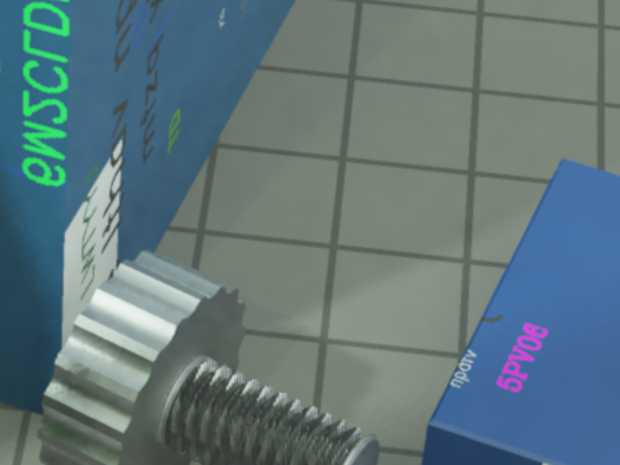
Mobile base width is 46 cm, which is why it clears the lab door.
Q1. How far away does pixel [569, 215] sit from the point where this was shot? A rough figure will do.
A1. approximately 59 cm

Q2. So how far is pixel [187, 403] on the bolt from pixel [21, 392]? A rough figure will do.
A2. approximately 5 cm

